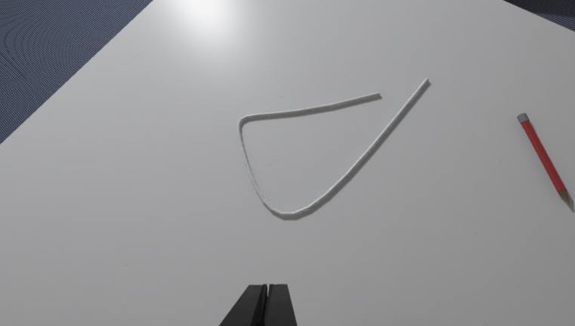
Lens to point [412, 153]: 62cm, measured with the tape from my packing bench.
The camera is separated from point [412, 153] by 62cm.
